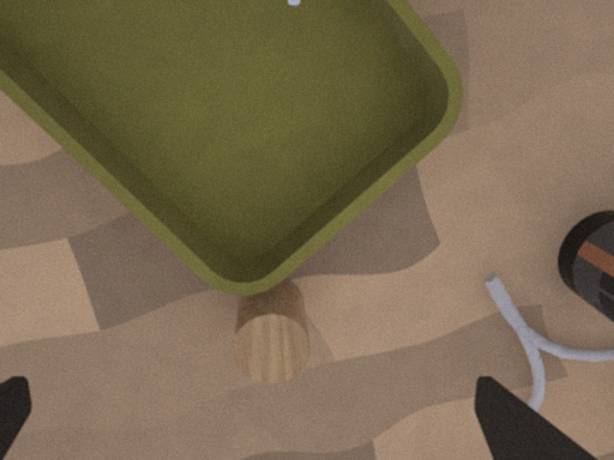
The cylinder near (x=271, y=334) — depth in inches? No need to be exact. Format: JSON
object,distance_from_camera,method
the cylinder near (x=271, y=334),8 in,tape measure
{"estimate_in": 8}

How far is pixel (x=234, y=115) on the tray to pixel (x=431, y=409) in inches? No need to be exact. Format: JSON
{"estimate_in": 7}

